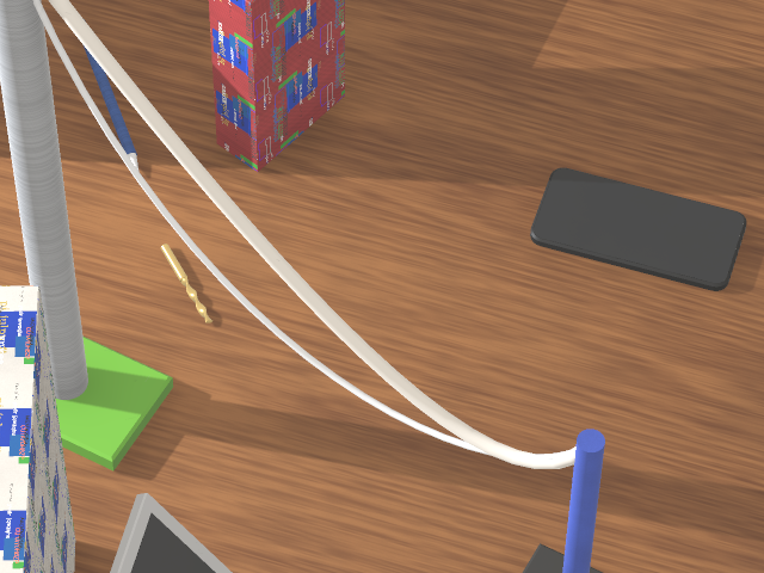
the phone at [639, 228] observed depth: 2.11 m
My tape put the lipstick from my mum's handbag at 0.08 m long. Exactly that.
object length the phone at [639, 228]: 0.14 m
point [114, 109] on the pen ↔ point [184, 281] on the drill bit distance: 0.16 m
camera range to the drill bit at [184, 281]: 2.08 m
